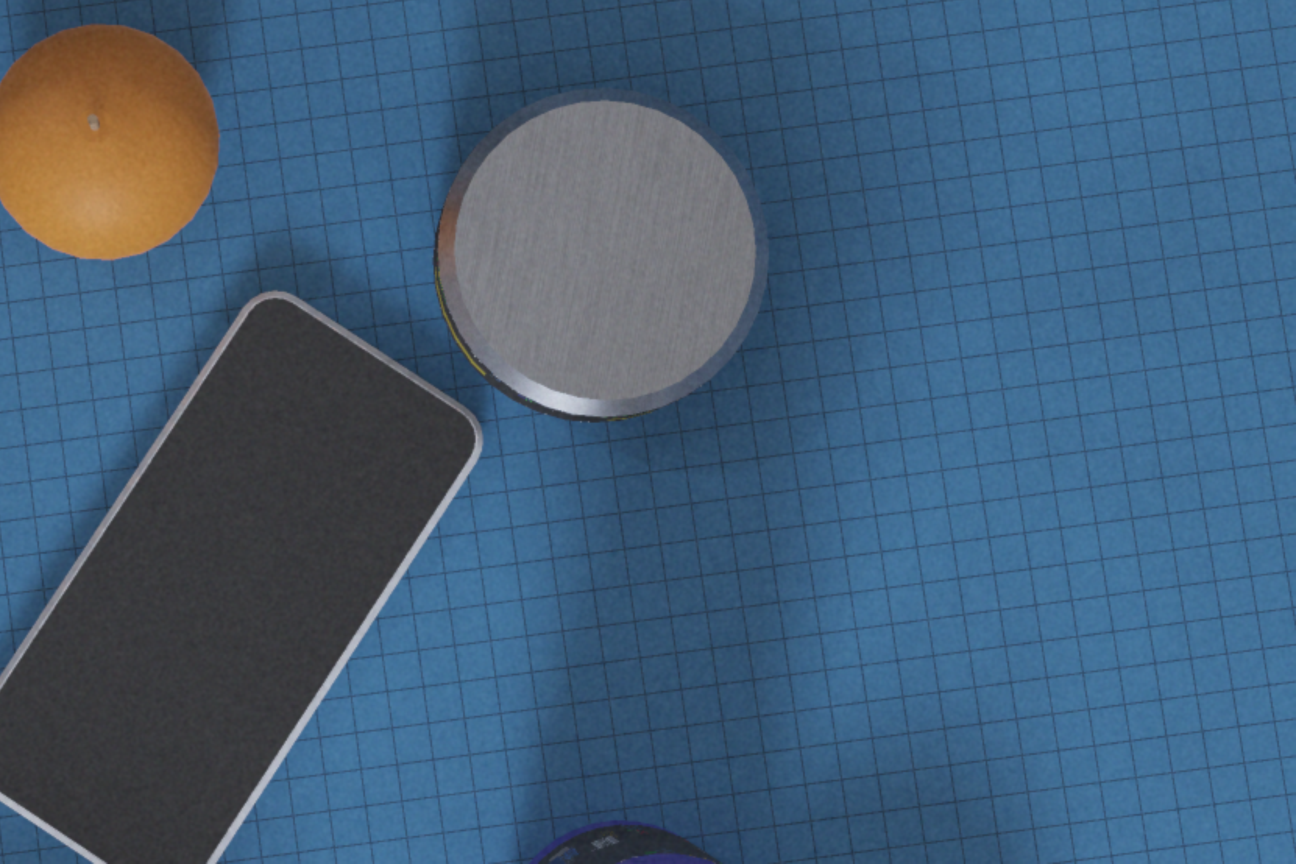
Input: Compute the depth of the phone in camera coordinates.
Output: 78.2 cm
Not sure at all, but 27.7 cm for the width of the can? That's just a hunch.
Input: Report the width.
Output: 8.6 cm
